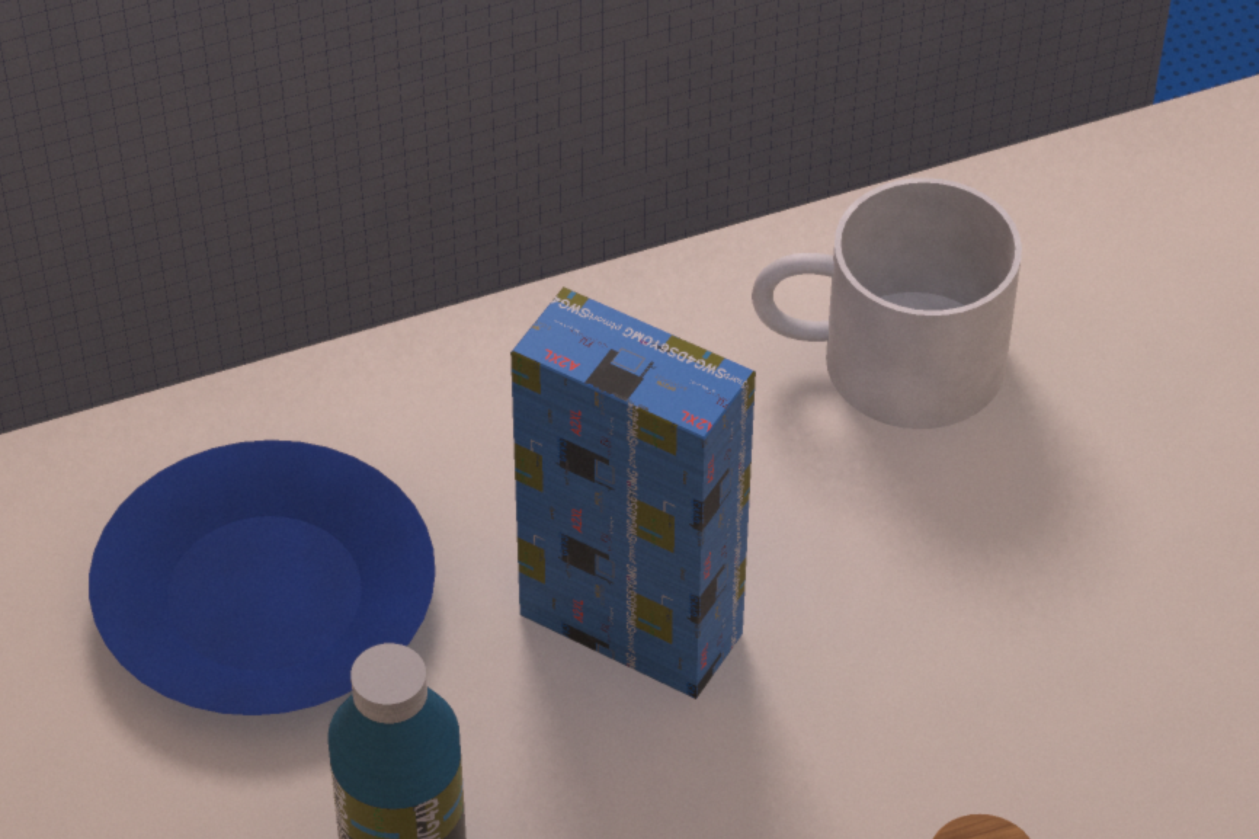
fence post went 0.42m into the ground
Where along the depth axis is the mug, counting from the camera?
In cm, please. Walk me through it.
Real span ≈ 11.2 cm
Edges: (832, 382), (998, 204)
Apparent span = √((998 - 832)² + (382 - 204)²) = 243 px
Focal length ≈ 3530 px
Distance = focal length × real span / apparent span = 3530 × 11.2 / 243 = 162.7 cm
